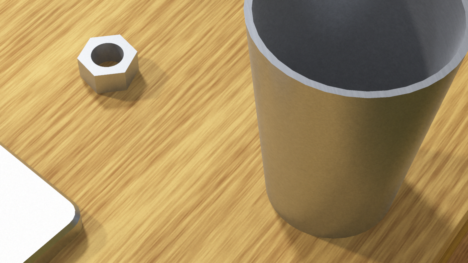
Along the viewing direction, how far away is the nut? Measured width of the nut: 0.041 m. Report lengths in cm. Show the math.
Actual size ≈ 4.1 cm (given)
Opposite edges: (78, 67), (137, 60)
Apparent size = √((137 − 78)² + (67 − 60)²) = 59 px
Focal length ≈ 950 px
Depth = focal length × actual size / apparent size = 950 × 4.1 / 59 = 66.0 cm
